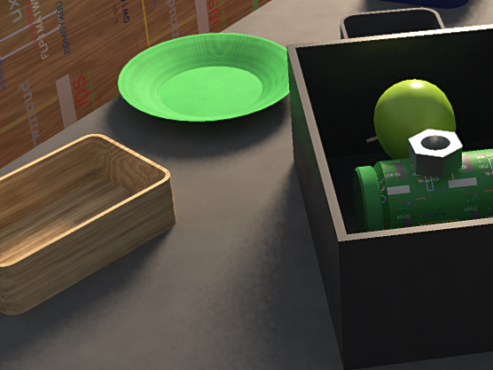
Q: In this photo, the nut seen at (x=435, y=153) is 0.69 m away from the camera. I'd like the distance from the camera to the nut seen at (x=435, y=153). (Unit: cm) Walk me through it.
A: Depth = 69.0 cm (from the question)
There's nothing to calculate: the depth is 69.0 cm.
